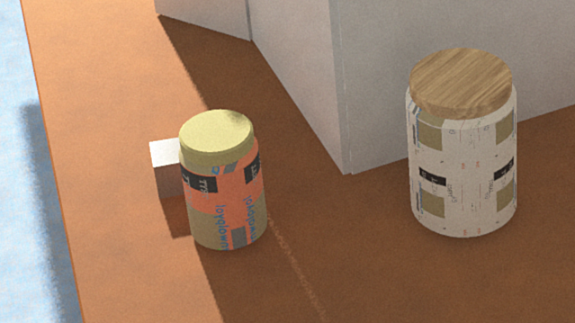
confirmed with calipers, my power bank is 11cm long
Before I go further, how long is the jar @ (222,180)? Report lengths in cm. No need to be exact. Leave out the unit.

12

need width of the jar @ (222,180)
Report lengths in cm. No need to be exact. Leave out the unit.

6

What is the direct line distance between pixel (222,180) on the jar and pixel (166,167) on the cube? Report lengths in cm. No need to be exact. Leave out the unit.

11

